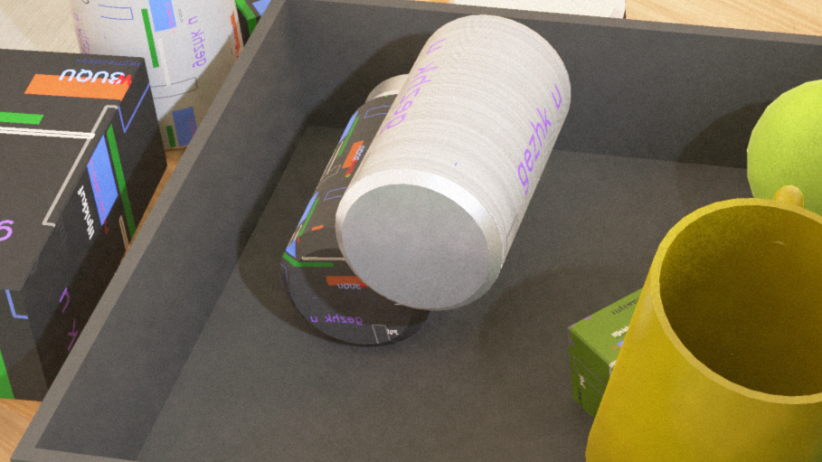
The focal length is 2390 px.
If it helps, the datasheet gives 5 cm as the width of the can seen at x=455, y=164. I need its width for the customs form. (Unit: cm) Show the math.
Real span ~ 5.0 cm (from the question)
There's nothing to calculate: the width is 5.0 cm.
